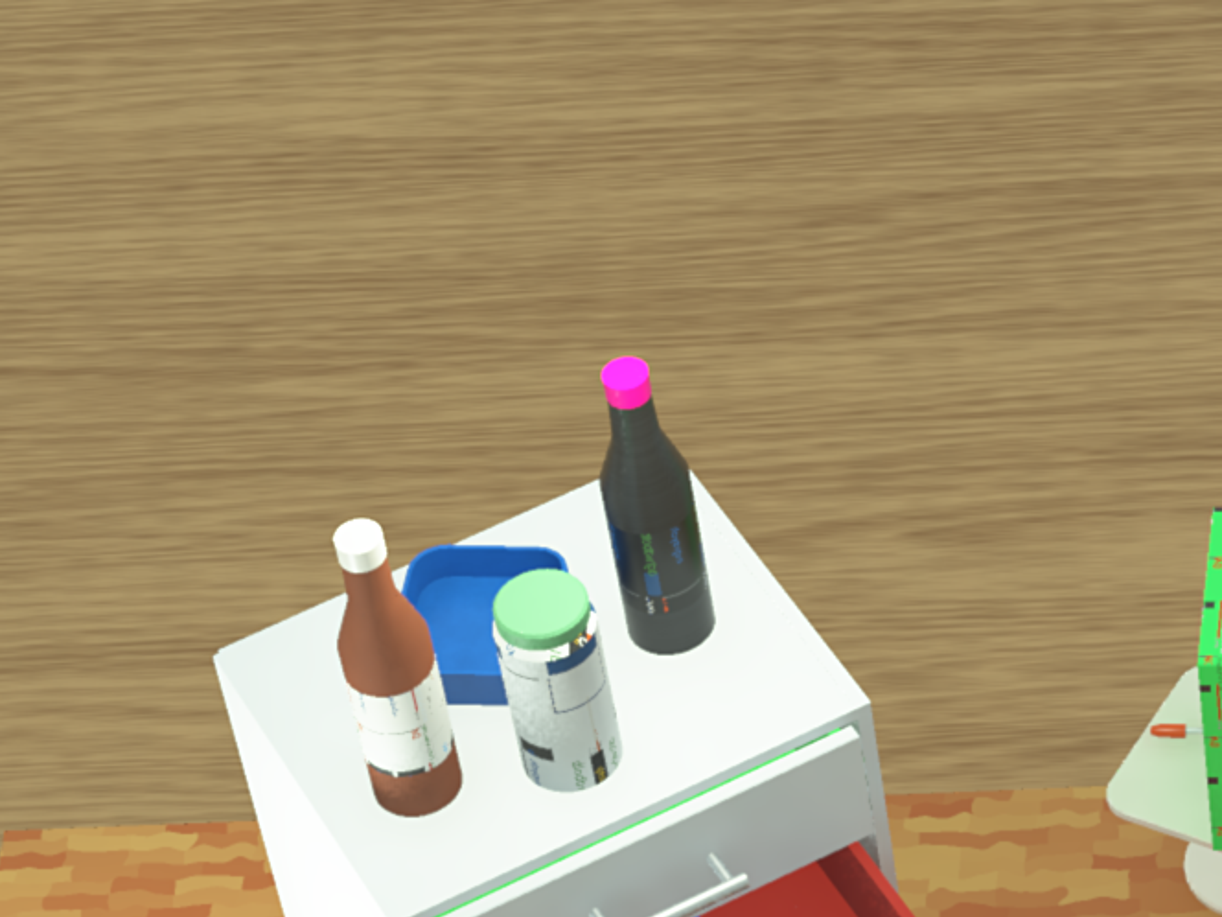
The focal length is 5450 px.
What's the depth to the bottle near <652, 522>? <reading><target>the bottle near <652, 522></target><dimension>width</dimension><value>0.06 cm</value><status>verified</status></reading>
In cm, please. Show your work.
0.06 cm can't be right, so I'll go by the picture.
Physical size ≈ 5.8 cm
Edge pixels: (606, 514), (693, 497)
Size in the image = √((693 - 606)² + (514 - 497)²) = 89 px
Distance from the camera = focal length × physical size / size in the image = 5450 × 5.8 / 89 = 355.2 cm
